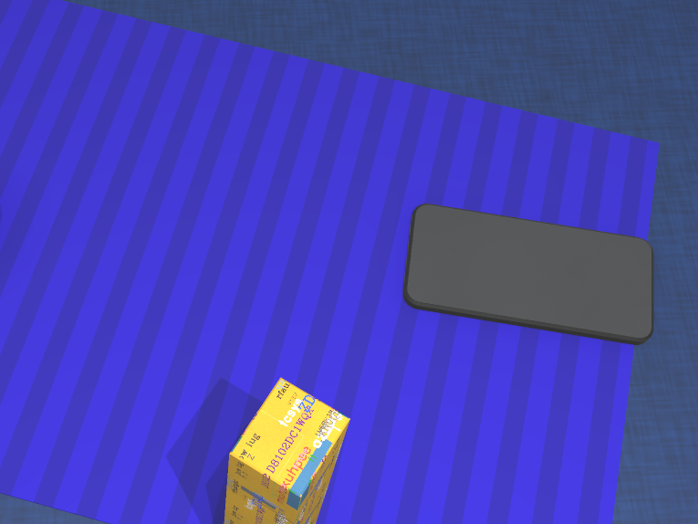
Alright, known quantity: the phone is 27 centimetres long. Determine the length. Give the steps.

Physical size = 27.0 cm (as stated)
There's nothing to calculate: the length is 27.0 cm.
